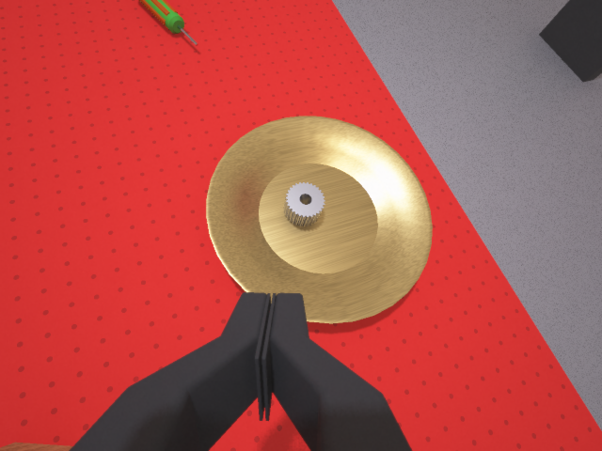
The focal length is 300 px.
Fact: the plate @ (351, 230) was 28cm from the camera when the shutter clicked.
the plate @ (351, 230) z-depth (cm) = 28
